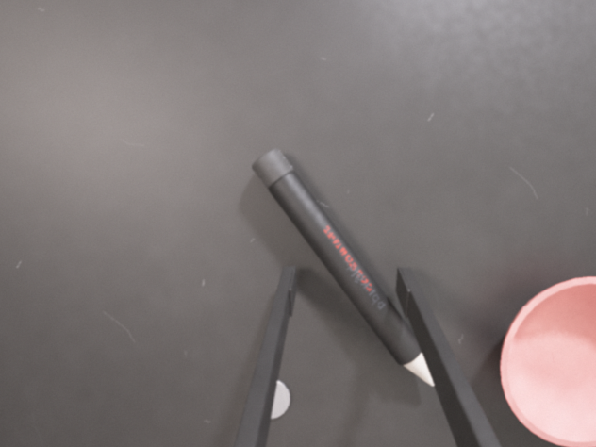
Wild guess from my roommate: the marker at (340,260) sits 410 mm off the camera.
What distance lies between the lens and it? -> 163 mm.
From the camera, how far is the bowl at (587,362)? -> 170 mm or so.
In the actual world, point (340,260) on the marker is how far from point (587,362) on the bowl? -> Just about 141 mm.
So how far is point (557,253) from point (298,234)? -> ~135 mm
